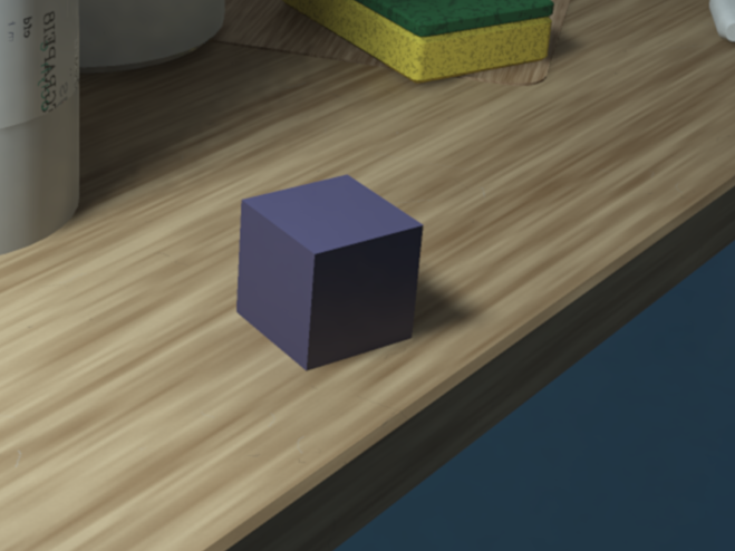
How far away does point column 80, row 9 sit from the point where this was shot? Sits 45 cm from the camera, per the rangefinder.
45 cm
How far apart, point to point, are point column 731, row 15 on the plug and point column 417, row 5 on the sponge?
Approximately 11.3 cm
